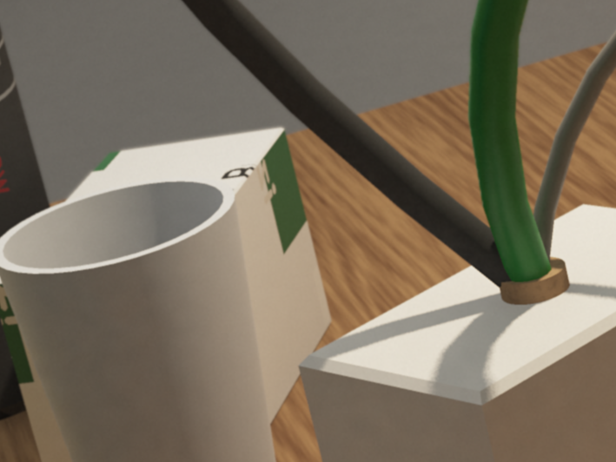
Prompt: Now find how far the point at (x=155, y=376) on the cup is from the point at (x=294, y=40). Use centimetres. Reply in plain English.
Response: roughly 352.3 centimetres

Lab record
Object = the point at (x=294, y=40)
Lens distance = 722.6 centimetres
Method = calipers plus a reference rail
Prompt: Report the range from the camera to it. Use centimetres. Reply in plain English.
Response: From what you told me, 722.6 centimetres.

